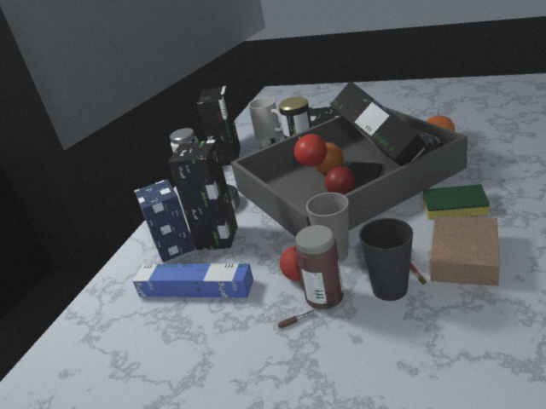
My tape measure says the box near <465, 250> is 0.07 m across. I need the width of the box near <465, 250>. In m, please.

0.07 m

